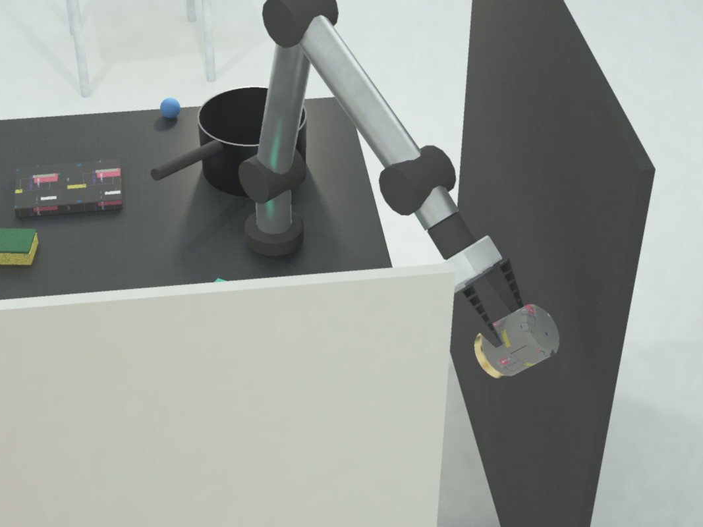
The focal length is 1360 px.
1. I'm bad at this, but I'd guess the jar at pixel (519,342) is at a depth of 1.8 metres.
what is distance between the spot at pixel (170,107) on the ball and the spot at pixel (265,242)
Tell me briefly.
Close to 0.47 metres.
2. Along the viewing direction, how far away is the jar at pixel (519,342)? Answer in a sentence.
It's about 1.96 metres away.
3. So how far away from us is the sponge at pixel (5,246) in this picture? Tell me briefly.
2.32 metres from the camera.
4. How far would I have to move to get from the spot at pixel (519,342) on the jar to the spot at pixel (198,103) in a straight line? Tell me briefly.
roughly 2.28 metres
